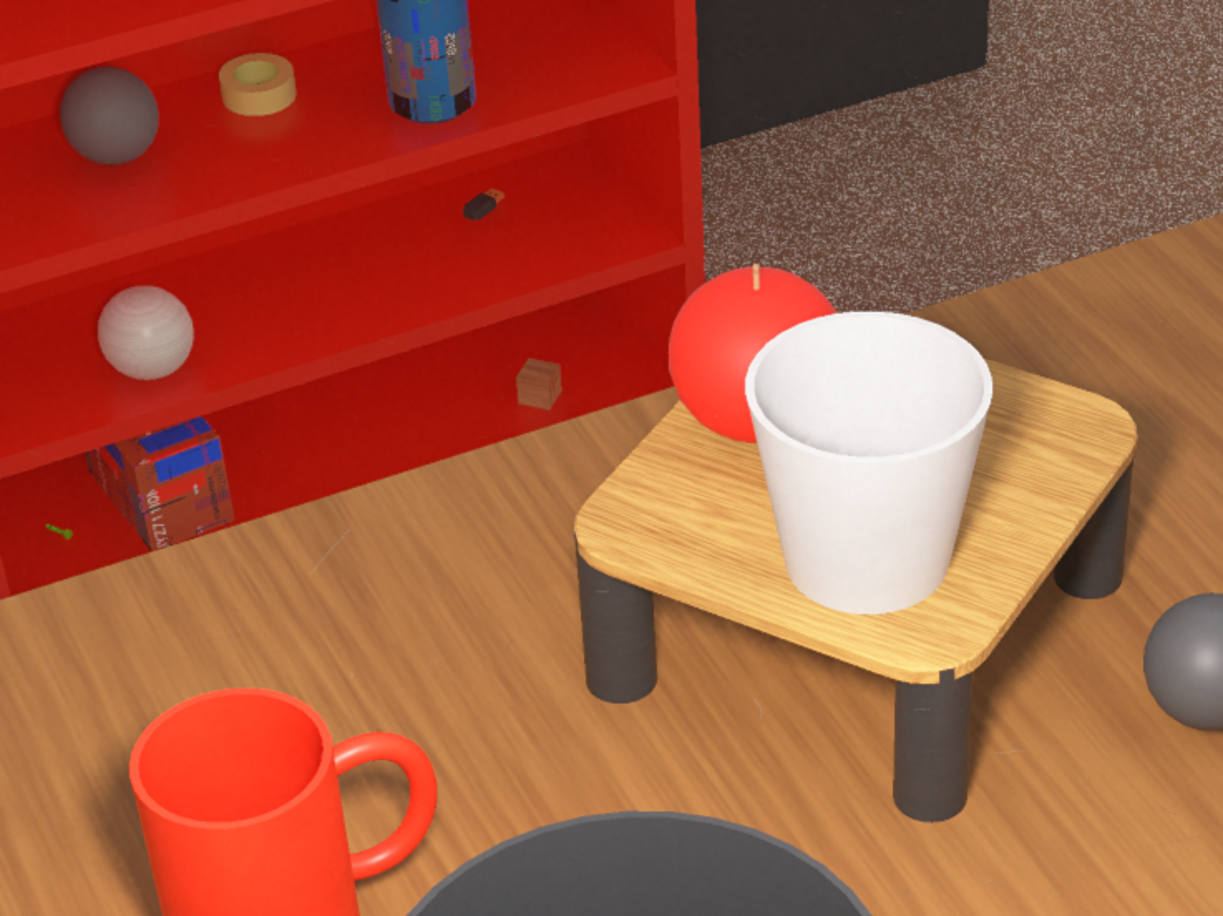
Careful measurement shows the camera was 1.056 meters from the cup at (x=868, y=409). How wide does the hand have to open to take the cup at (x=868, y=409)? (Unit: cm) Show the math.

Depth = 105.6 cm, as given
Endpoints: (756, 433), (968, 487)
Size in pixels = √((968 - 756)² + (487 - 433)²) = 219 px
Focal length ≈ 2950 px
Real size = depth × size in pixels / focal length = 105.6 × 219 / 2950 = 7.8 cm
